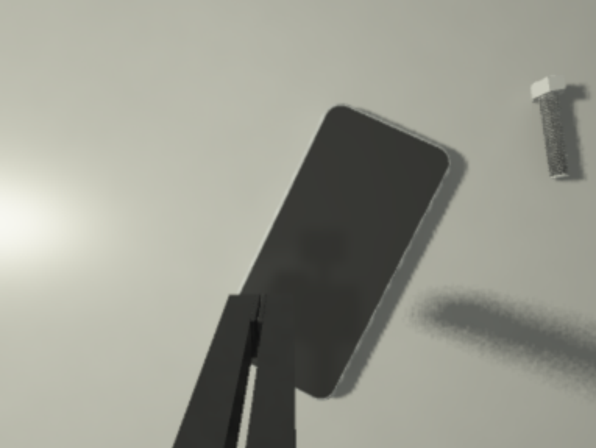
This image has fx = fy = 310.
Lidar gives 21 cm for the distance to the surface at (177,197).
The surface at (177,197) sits 21 cm from the camera.
